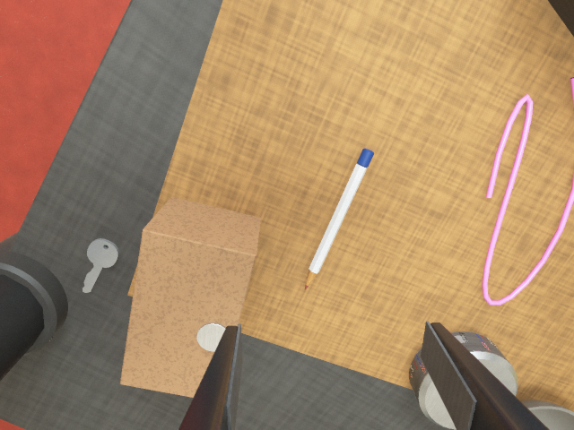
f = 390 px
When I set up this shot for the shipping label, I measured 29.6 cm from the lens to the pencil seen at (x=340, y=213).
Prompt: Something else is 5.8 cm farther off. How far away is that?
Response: 35.4 cm.

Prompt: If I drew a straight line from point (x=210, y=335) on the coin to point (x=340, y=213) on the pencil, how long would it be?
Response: 12.9 cm.

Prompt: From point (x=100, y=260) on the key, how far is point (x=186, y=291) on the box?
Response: 10.8 cm.

